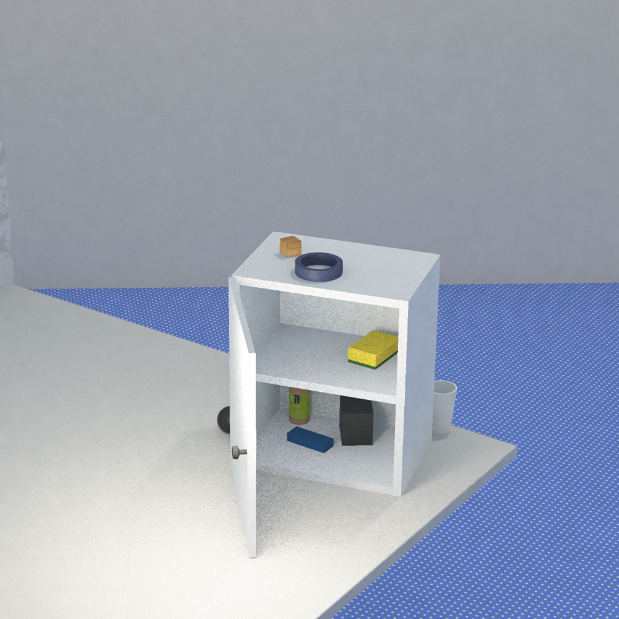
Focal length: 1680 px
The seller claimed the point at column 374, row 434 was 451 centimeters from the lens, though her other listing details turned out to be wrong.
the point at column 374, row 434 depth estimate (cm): 375
